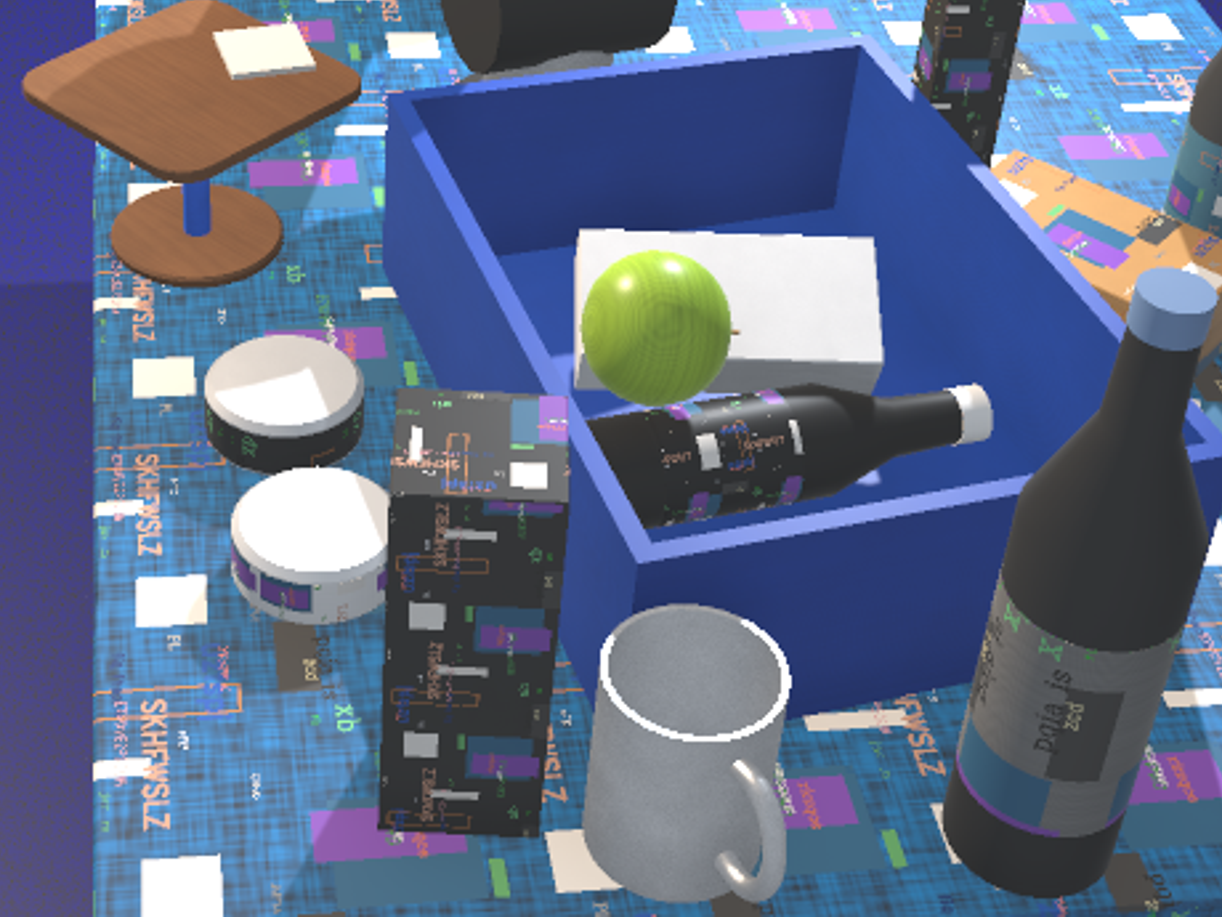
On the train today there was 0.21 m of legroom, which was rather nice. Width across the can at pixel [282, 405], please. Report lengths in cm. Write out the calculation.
Distance from the camera ≈ 120.7 cm
Edge pixels: (205, 405), (362, 405)
Size in the image = 362 - 205 = 157 px
Focal length ≈ 2310 px
Physical size = distance from the camera · size in the image / focal length = 120.7 · 157 / 2310 = 8.2 cm
